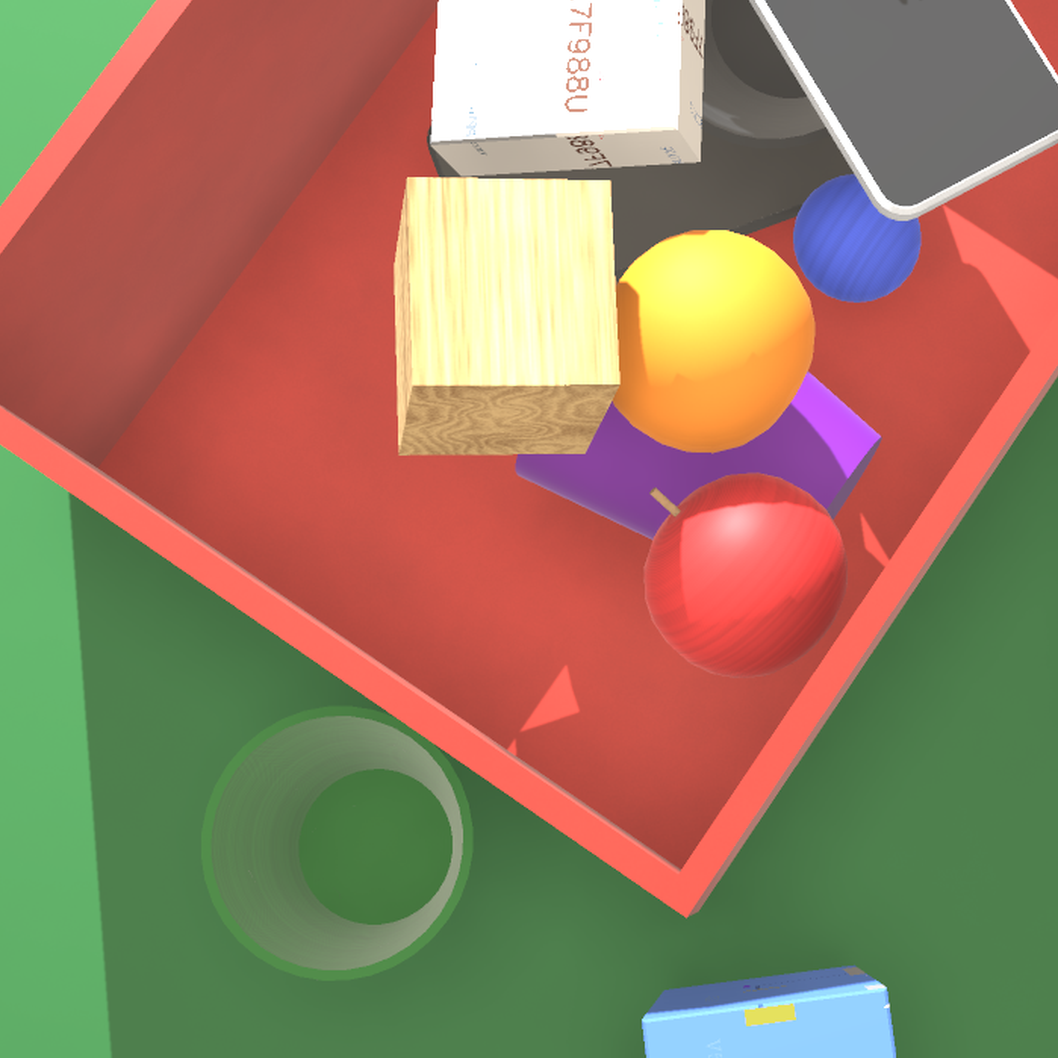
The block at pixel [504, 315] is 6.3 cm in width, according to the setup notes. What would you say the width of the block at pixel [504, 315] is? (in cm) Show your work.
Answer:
Real span = 6.3 cm (from the question)
There's nothing to calculate: the width is 6.3 cm.
